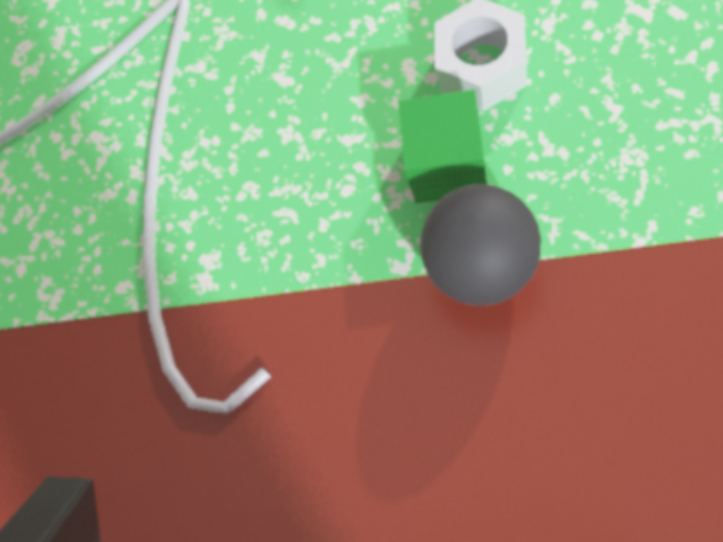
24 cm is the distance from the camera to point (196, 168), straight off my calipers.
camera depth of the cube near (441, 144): 21 cm
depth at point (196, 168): 24 cm
